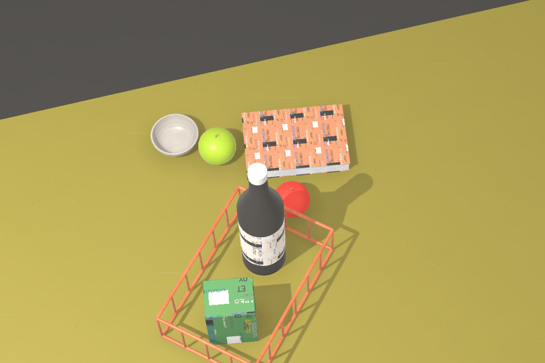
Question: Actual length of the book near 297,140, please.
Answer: Approx. 19 cm

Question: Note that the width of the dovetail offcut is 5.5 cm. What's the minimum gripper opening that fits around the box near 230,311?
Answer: Approx. 8 cm

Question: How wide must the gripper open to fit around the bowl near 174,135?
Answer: Approx. 9 cm

